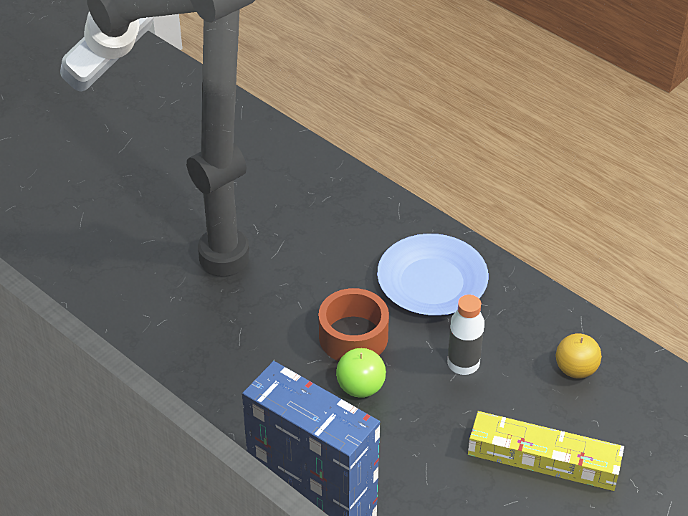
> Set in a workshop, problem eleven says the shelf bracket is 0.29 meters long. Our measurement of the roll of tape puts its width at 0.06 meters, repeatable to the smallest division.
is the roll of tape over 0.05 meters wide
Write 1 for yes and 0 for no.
1
